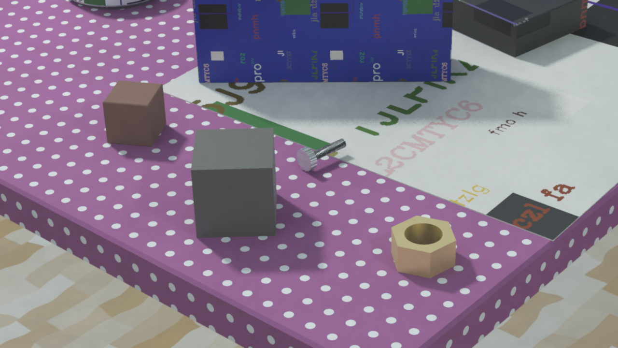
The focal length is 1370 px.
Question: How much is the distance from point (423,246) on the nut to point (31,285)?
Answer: Approx. 153.2 centimeters.

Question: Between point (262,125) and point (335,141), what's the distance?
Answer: Approx. 6.1 centimeters.

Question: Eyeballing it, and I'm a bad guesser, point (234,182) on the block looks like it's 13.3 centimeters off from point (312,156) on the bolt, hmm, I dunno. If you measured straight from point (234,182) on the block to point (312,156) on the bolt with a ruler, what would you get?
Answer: Approx. 8.2 centimeters.

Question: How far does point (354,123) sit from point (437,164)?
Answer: Approx. 7.3 centimeters.

